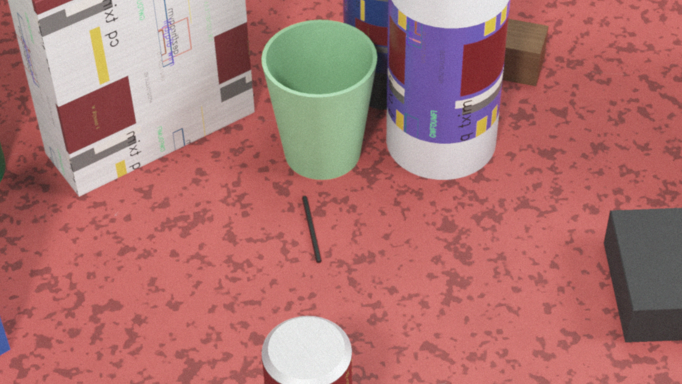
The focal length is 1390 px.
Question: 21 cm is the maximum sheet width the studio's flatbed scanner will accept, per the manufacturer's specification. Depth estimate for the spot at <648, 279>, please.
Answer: 96.6 cm

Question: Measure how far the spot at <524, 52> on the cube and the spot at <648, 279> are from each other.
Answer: 25 cm

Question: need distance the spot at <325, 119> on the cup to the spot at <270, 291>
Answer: 13.3 cm

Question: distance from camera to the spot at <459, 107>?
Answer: 103 cm

